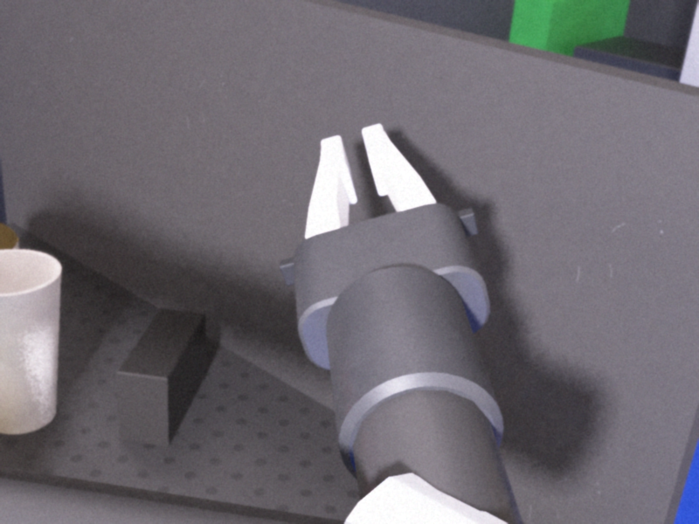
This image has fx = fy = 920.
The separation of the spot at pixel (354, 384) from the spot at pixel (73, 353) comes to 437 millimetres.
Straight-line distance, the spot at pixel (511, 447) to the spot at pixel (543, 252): 120 millimetres.
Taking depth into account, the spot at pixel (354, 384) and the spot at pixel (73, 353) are 437 millimetres apart.
